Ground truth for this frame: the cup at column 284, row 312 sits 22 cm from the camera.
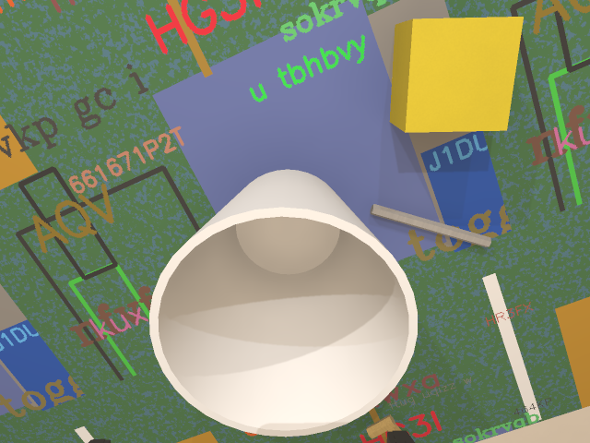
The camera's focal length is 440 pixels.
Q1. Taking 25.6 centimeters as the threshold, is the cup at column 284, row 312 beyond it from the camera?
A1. Nope.

